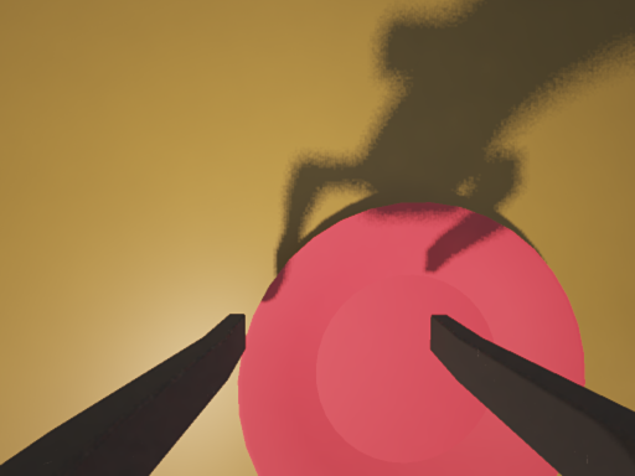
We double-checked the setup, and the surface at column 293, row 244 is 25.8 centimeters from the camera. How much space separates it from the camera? The answer is 25.8 centimeters.
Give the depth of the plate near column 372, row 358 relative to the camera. 25.9 centimeters.
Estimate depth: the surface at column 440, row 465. Depth: 26.2 centimeters.
